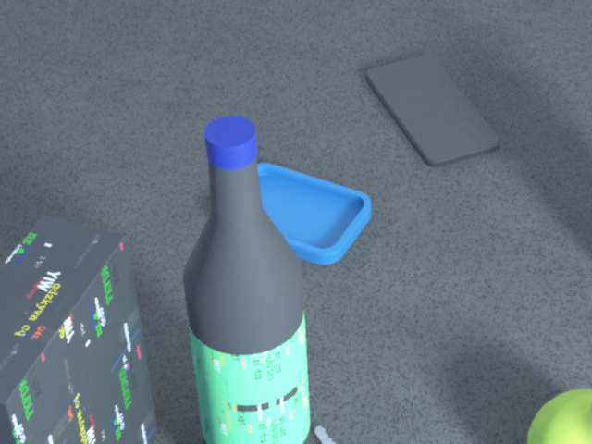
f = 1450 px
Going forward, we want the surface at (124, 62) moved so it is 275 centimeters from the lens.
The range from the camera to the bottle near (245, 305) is 89 centimeters.
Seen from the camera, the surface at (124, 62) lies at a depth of 142 centimeters.
